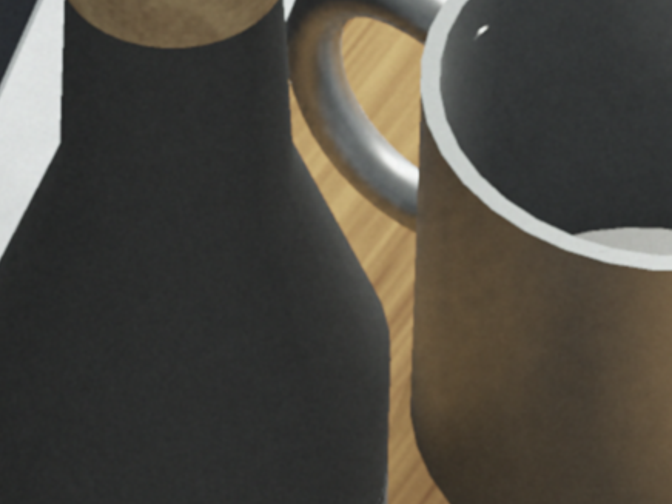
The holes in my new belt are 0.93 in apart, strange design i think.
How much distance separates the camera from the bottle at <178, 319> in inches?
About 28.9 in.
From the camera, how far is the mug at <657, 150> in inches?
About 37.5 in.
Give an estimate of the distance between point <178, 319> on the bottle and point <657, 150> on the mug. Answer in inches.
About 9.1 in.
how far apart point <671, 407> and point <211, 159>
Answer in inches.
About 7.1 in.
